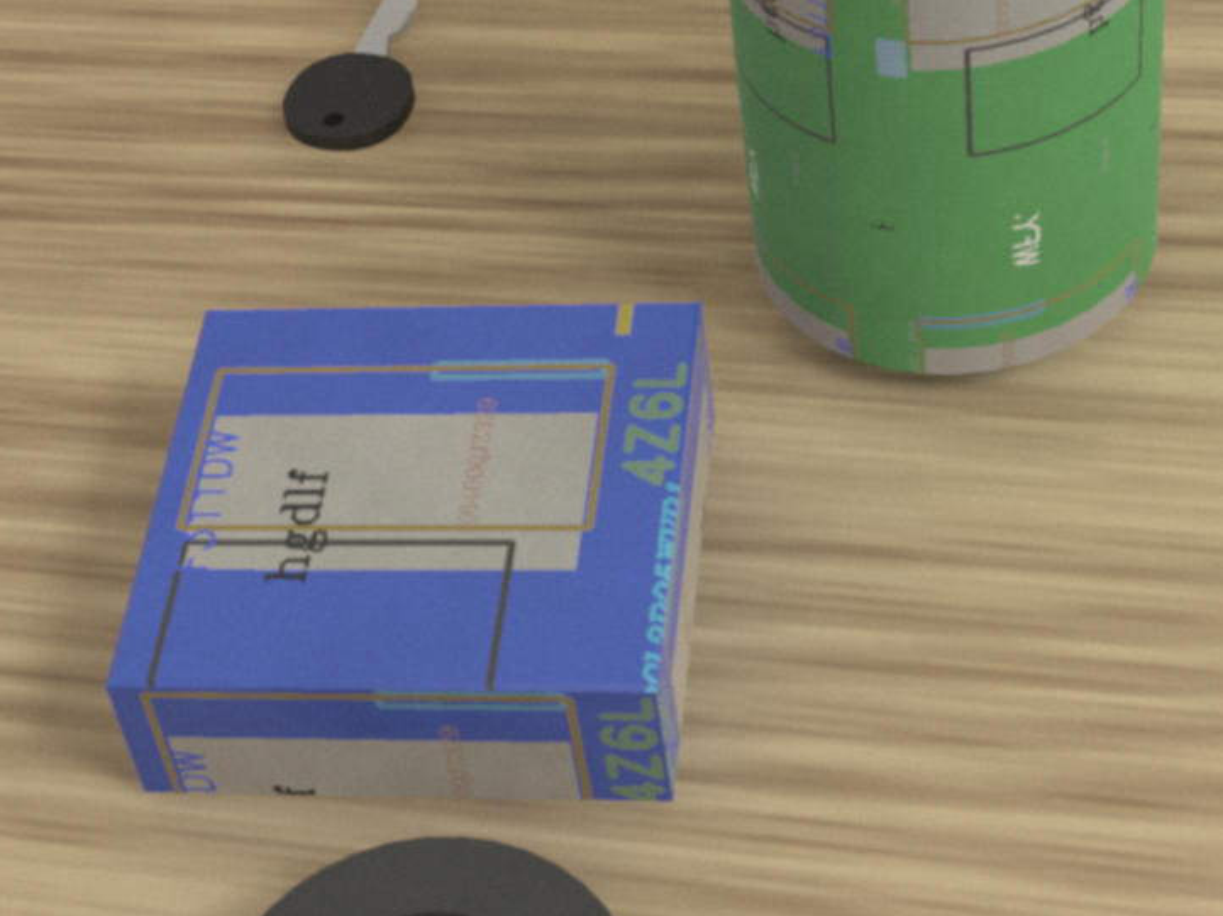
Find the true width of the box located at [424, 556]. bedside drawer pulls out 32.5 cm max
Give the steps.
Depth: about 45.3 cm
Edges: (145, 543), (699, 552)
Apparent span = sqrt((699 - 145)^2 + (552 - 543)^2) = 554 px
Focal length: about 3000 px
True span = depth * apparent span / focal length = 45.3 * 554 / 3000 = 8.4 cm
